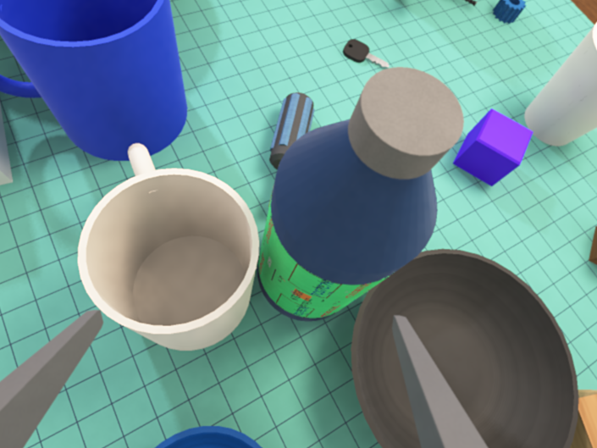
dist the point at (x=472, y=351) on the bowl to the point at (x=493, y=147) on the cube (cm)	14
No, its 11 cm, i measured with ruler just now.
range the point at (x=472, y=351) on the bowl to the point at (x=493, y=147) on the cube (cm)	11
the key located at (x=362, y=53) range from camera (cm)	26
